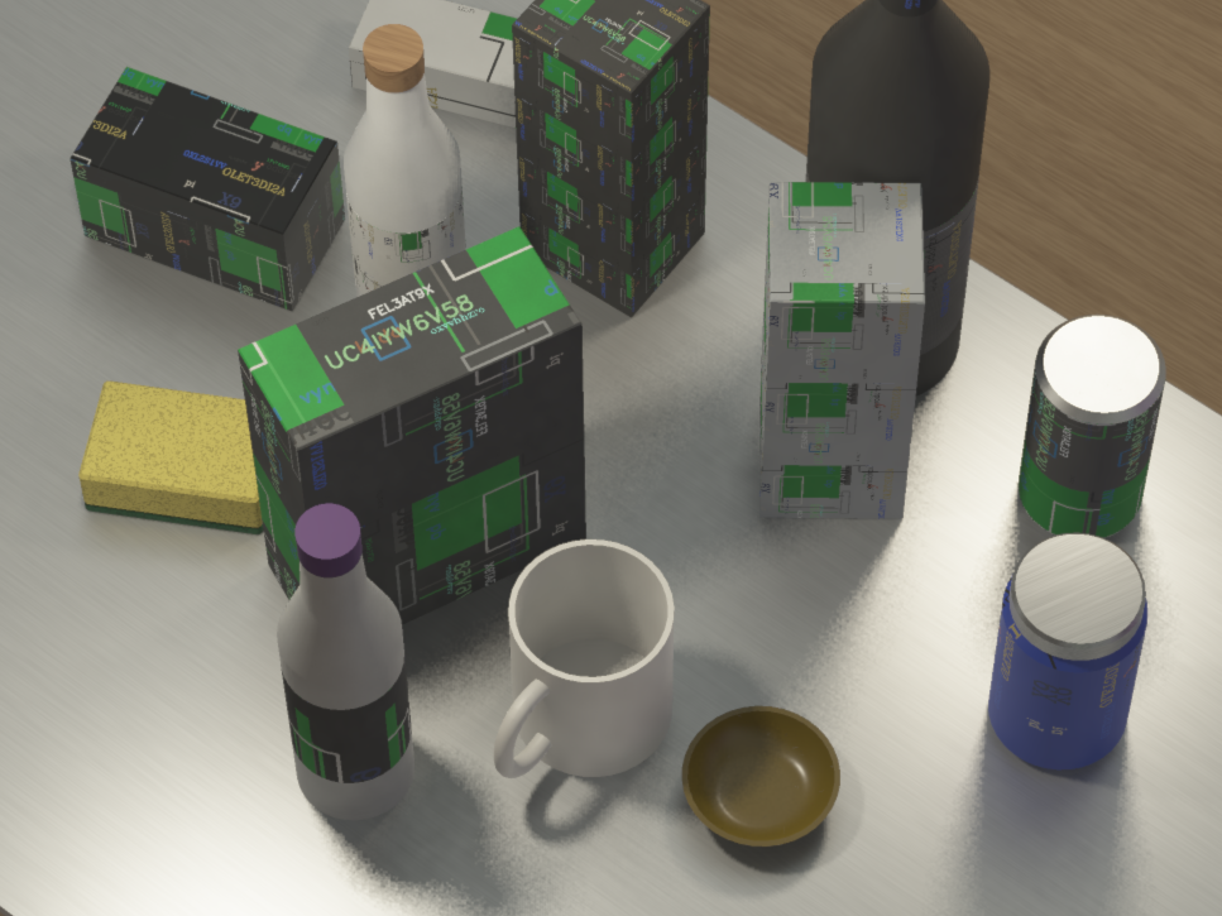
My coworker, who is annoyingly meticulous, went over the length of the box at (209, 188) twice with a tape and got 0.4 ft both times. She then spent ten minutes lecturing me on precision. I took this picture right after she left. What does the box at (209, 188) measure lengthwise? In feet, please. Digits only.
0.4
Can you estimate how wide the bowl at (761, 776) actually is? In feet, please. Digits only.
0.2
